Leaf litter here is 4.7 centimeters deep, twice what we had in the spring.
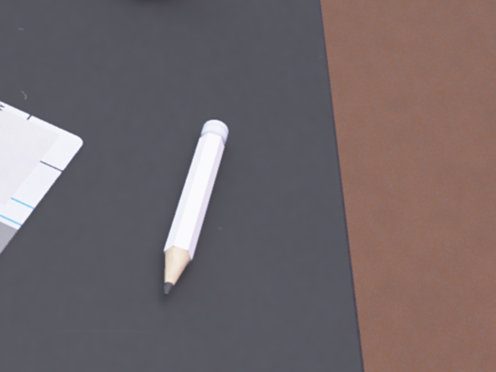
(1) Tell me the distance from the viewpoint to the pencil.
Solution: 34.5 centimeters
